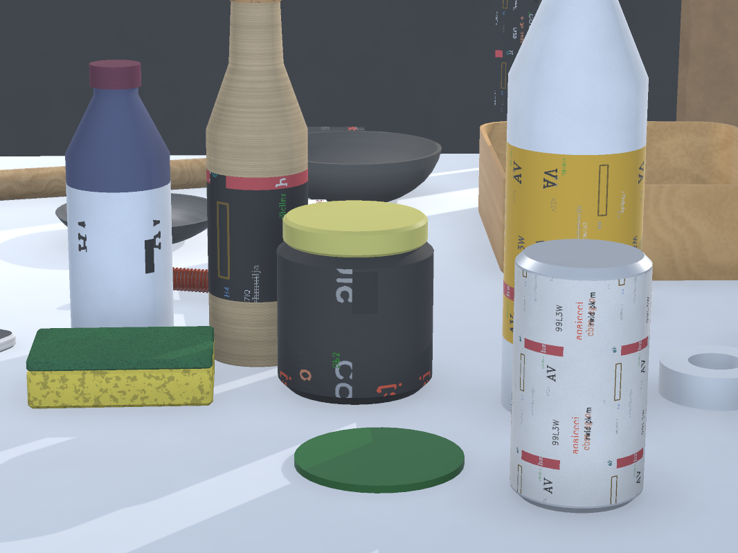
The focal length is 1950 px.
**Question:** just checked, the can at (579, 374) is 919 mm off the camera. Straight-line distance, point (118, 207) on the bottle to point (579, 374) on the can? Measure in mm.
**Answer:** 345 mm

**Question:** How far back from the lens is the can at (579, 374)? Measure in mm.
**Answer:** 919 mm

